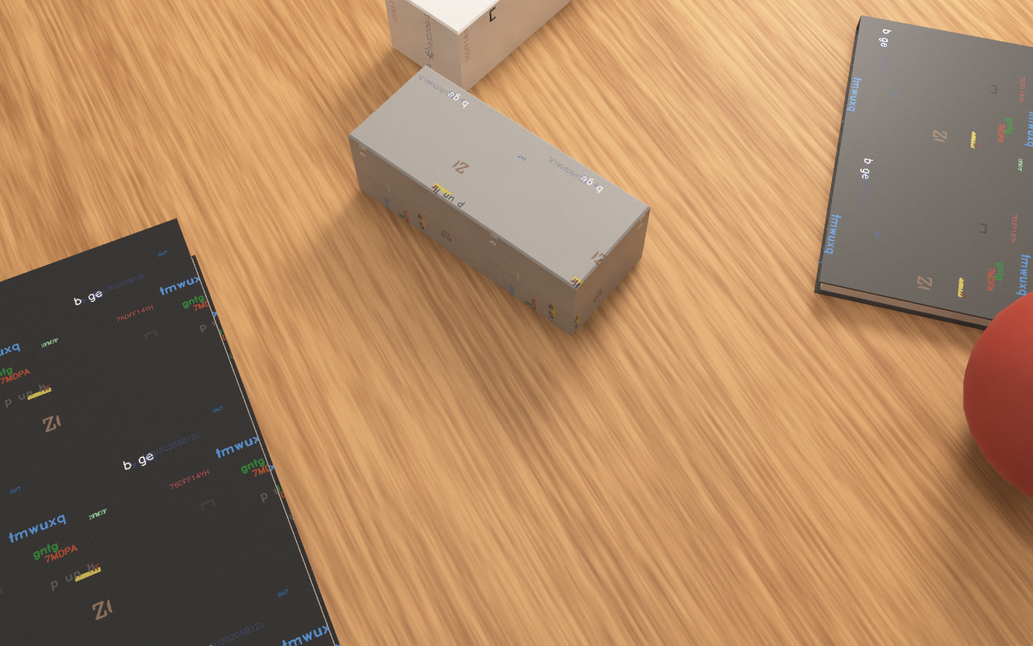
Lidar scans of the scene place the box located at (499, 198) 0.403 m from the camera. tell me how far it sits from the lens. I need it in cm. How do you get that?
Depth = 40.3 cm (from the question)
No estimate is needed, so the answer is 40.3 cm.
